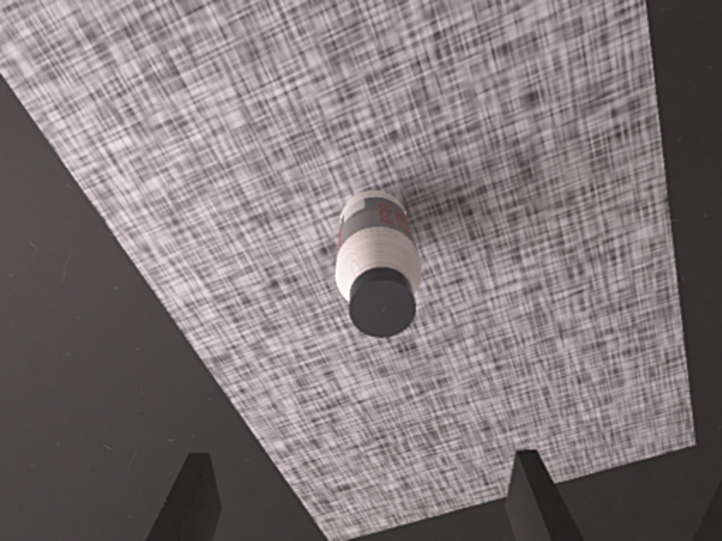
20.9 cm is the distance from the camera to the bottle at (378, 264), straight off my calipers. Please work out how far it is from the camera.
20.9 cm.

